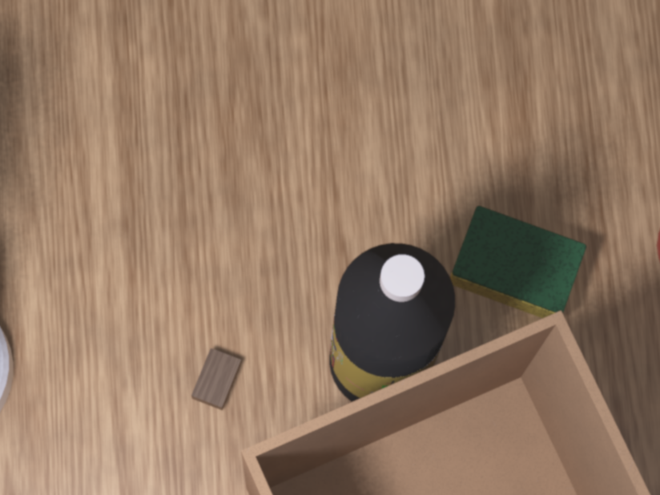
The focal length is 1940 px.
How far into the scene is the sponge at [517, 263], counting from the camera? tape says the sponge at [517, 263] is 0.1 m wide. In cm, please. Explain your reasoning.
True size = 10.0 cm (as stated)
Edge pixels: (462, 244), (573, 284)
Size in pixels = √((573 - 462)² + (284 - 244)²) = 118 px
Distance from the camera = focal length × true size / size in pixels = 1940 × 10.0 / 118 = 164.4 cm
